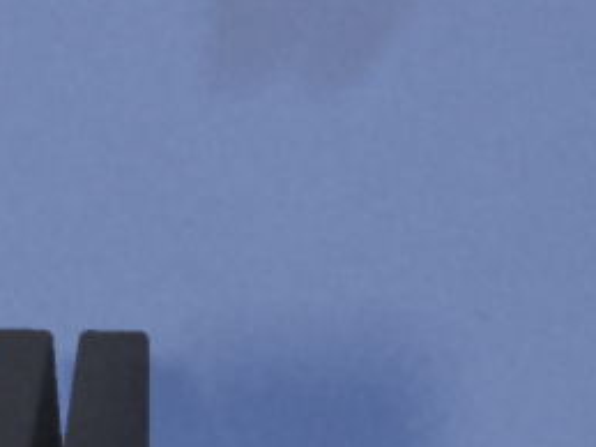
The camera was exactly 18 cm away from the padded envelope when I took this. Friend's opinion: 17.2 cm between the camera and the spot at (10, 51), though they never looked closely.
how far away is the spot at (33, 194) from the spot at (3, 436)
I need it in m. Approximately 0.04 metres
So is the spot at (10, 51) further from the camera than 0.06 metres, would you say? Yes
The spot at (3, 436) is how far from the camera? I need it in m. Approximately 0.069 metres
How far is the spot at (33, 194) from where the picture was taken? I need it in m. Approximately 0.101 metres
